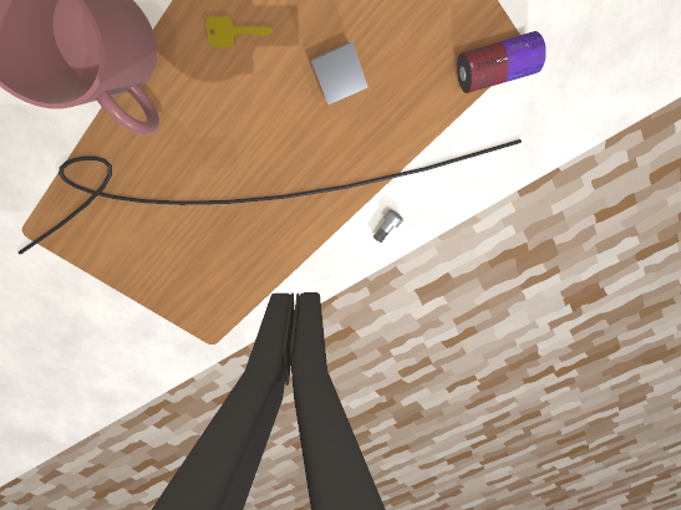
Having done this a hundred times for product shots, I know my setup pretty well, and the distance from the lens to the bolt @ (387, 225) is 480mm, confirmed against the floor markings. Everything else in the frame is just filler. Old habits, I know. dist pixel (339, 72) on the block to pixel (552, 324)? 2203mm
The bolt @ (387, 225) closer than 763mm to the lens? yes
